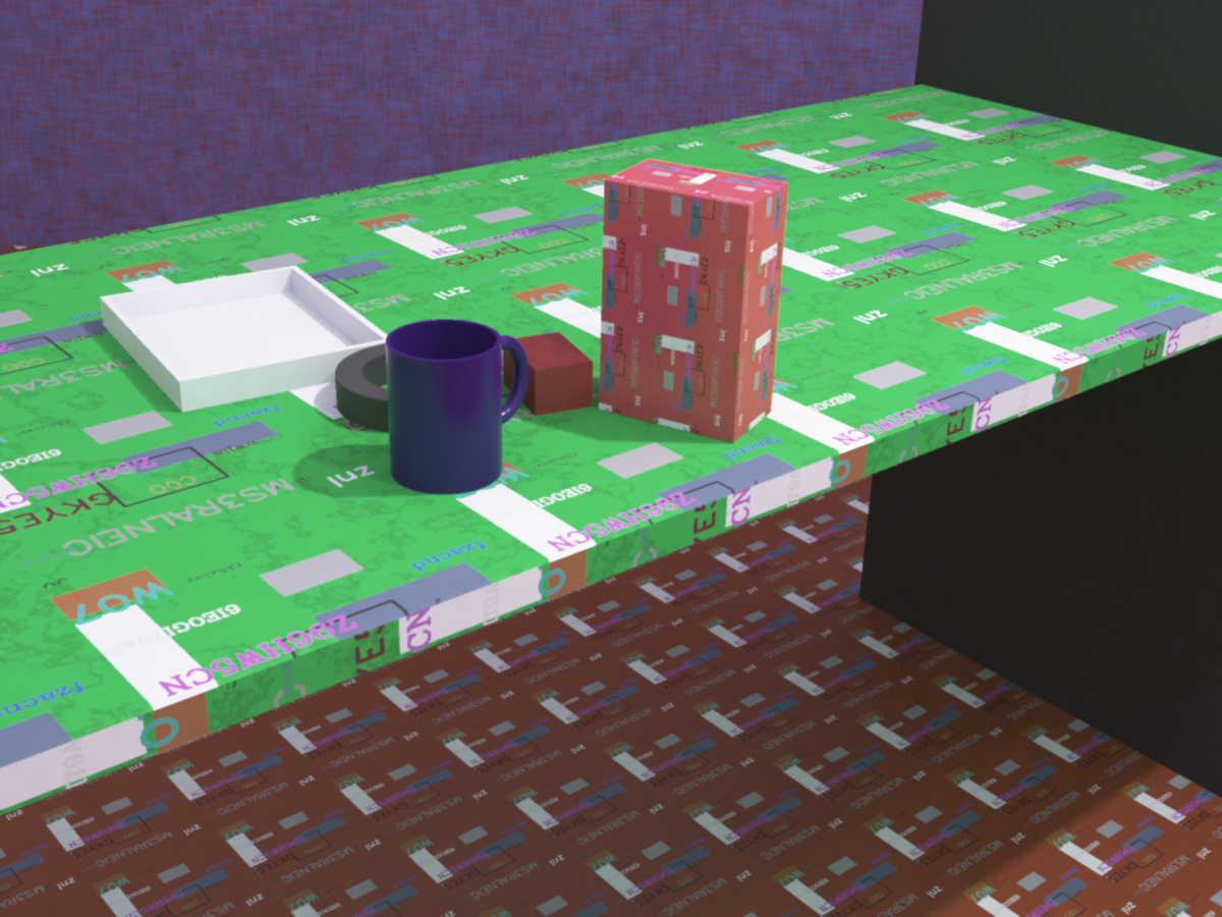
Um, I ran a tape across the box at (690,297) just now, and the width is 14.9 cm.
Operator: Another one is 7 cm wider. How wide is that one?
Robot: 21.9 cm.
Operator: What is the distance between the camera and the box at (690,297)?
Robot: Around 129.9 cm.
